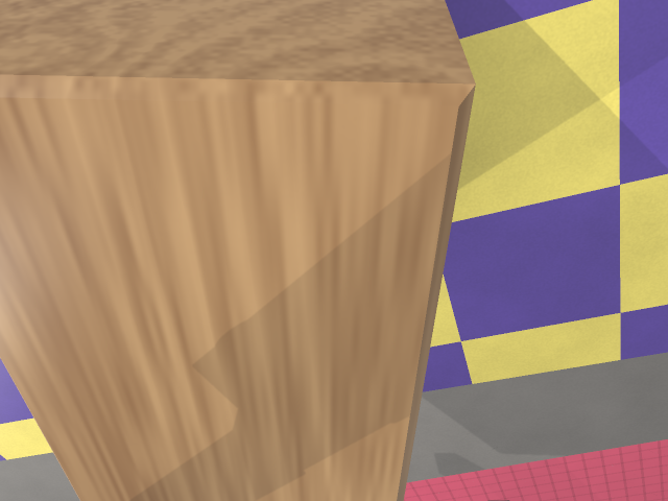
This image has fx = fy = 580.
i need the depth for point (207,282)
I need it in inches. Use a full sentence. The camera depth at point (207,282) is 2.5 inches.
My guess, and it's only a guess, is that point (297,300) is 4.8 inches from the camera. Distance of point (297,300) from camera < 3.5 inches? Yes.
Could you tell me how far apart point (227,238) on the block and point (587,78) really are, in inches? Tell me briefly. Straight-line distance, point (227,238) on the block to point (587,78): 4.4 inches.
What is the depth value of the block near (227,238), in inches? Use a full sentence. In camera coordinates, the block near (227,238) has a depth of 2.3 inches.
